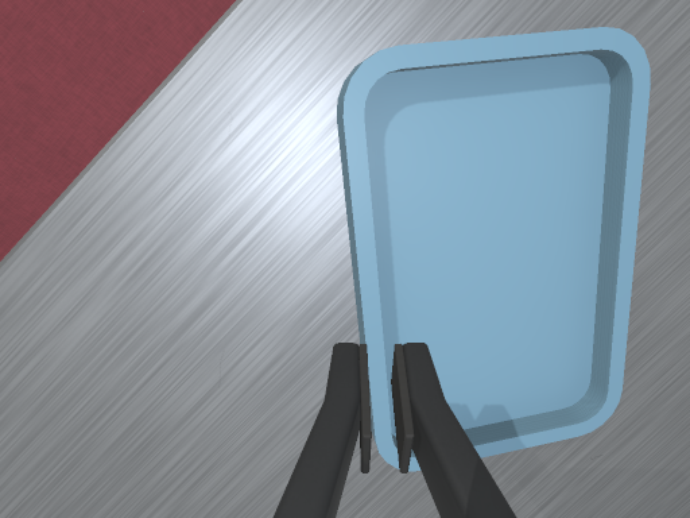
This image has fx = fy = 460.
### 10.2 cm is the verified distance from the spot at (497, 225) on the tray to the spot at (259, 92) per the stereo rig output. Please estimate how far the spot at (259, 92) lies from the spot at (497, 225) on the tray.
10.2 cm

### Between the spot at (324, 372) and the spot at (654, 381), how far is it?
Straight line: 16.1 cm.

